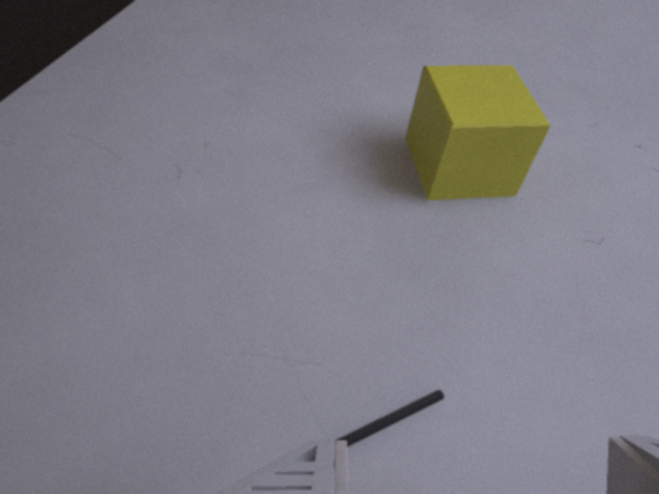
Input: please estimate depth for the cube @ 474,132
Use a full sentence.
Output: In camera coordinates, the cube @ 474,132 has a depth of 0.186 m.
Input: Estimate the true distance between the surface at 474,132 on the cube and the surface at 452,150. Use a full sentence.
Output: The segment joining the surface at 474,132 on the cube and the surface at 452,150 has a length of 0.009 m.
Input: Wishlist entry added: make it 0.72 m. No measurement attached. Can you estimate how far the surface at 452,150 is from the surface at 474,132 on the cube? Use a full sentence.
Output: The straight-line distance between the surface at 474,132 on the cube and the surface at 452,150 is 0.009 m.
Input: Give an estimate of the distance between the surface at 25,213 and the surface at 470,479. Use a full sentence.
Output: The distance from the surface at 25,213 to the surface at 470,479 is 0.159 m.
